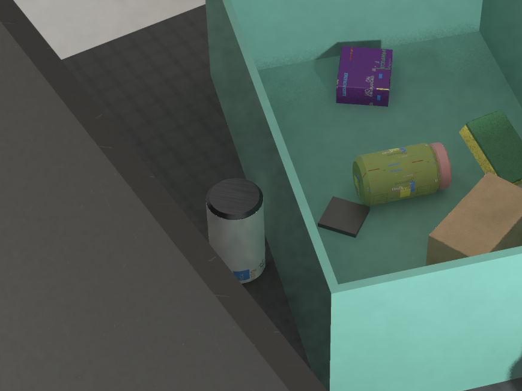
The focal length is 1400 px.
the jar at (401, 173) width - 6cm
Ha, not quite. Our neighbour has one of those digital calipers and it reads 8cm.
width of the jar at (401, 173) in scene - 8cm
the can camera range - 201cm
